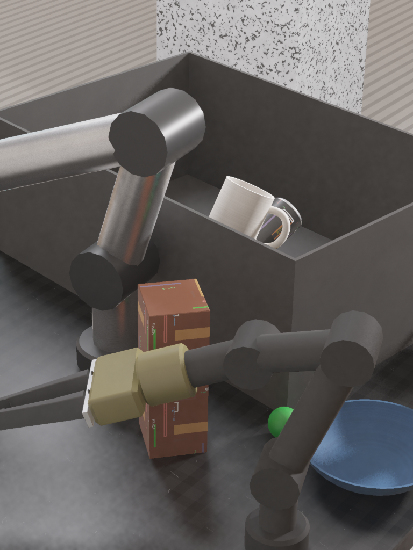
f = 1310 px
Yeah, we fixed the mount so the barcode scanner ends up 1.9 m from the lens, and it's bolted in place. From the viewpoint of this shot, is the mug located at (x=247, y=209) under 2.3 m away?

yes

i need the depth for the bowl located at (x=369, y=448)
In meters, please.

1.6 m

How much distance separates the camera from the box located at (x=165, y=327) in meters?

1.5 m

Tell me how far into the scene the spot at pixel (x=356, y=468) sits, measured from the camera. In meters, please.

1.5 m

